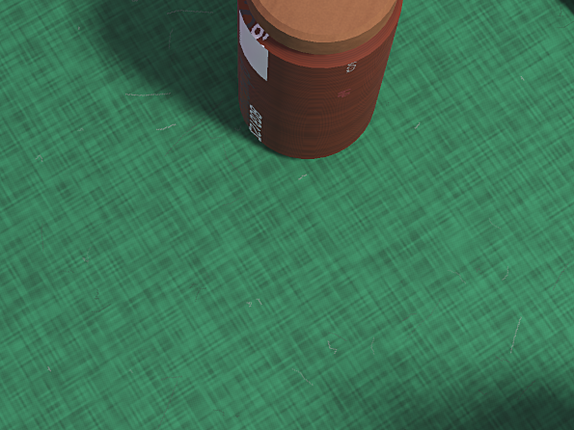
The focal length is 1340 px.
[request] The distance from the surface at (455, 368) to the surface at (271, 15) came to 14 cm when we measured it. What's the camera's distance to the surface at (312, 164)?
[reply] around 44.6 cm
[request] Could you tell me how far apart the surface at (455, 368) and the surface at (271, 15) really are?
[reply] 14 cm
